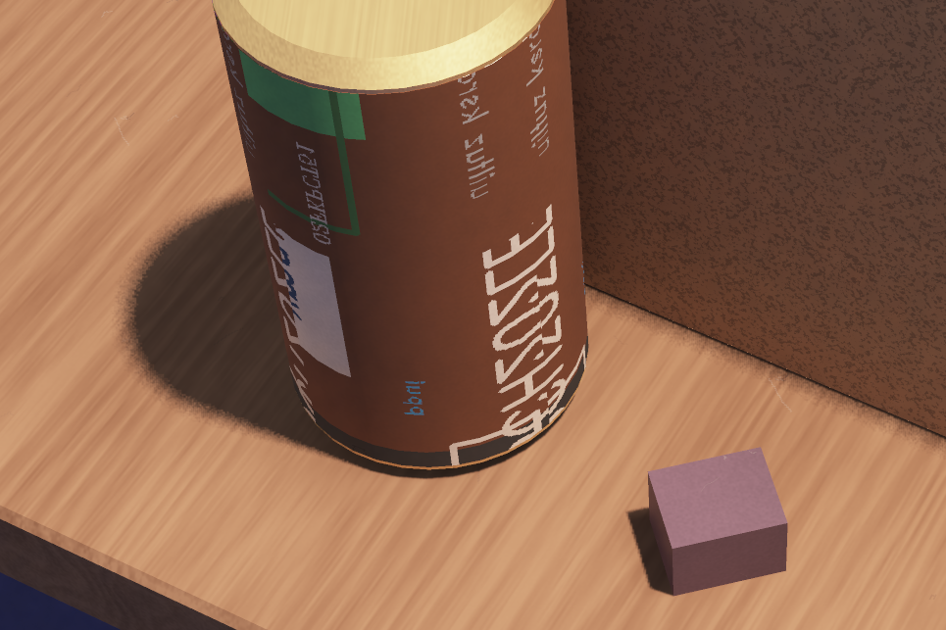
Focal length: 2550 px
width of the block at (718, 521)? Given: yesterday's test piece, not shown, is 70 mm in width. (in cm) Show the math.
Depth ≈ 52.1 cm
Endpoints: (655, 535), (781, 506)
Size in the image = √((781 - 655)² + (535 - 506)²) = 129 px
Actual size = depth · size in the image / focal length = 52.1 · 129 / 2550 = 2.6 cm
